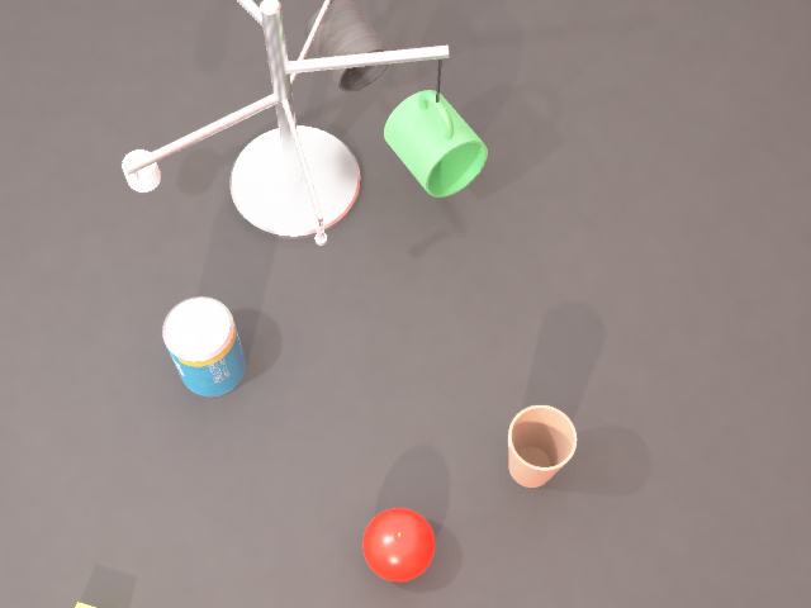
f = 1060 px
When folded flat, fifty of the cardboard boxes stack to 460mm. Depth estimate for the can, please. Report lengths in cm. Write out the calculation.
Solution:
Real size ≈ 6.9 cm
Opposite edges: (172, 357), (237, 336)
Size in pixels = √((237 - 172)² + (357 - 336)²) = 68 px
Depth = focal length · real size / size in pixels = 1060 · 6.9 / 68 = 107.6 cm
